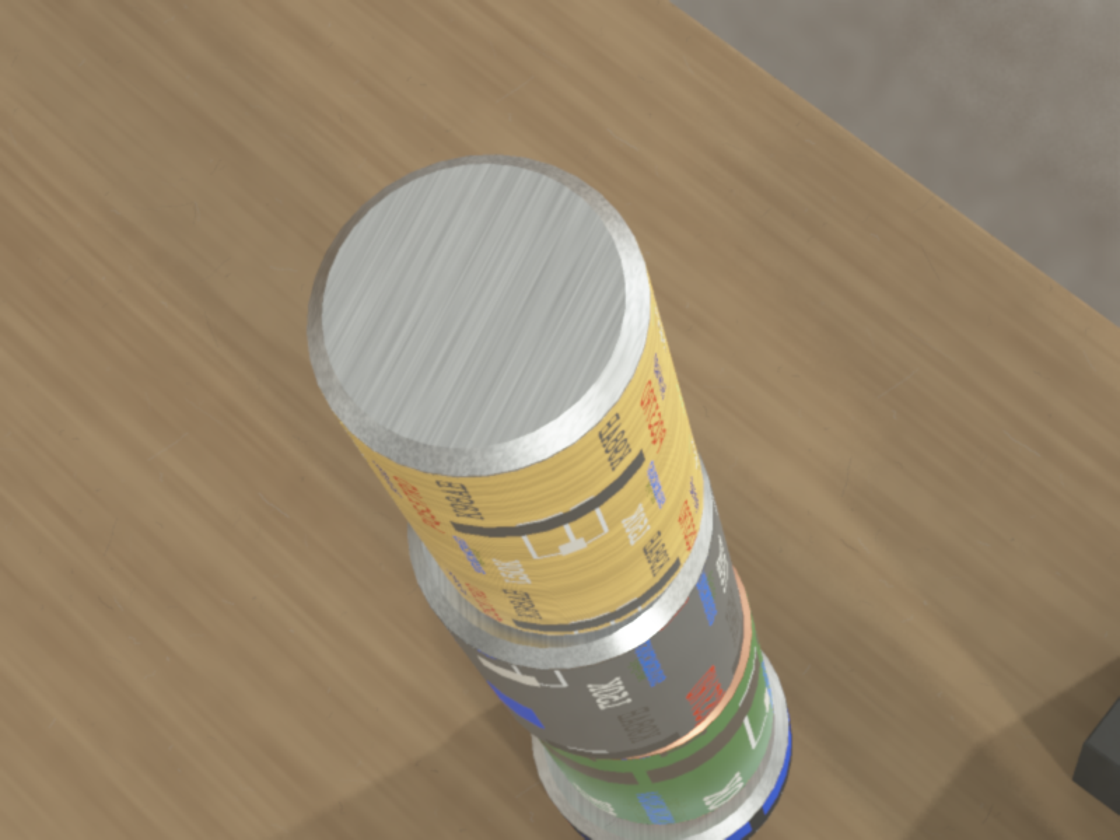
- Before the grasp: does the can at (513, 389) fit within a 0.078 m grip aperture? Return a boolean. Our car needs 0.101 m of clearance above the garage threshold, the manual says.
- True
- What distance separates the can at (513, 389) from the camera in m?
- Approx. 0.415 m
